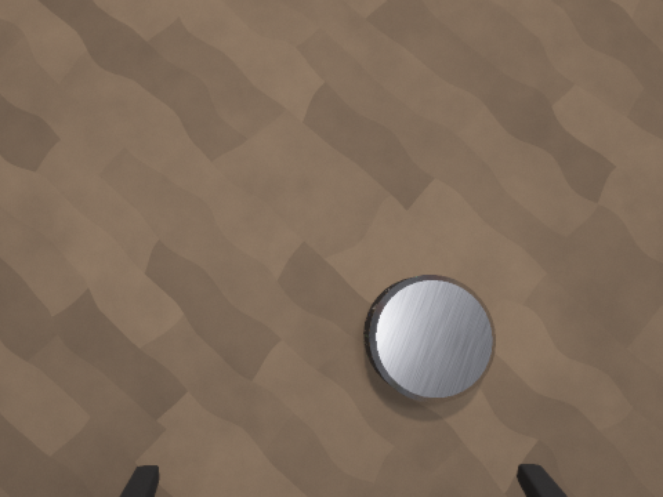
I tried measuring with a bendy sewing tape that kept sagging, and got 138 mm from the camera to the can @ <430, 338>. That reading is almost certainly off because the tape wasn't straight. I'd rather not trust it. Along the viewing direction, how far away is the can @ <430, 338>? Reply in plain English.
Depth: 344 mm.
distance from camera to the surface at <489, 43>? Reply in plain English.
409 mm, roughly.
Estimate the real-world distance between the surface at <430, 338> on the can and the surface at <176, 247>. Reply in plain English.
Approximately 192 mm.
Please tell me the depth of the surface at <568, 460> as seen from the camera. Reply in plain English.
I'd say 378 mm.
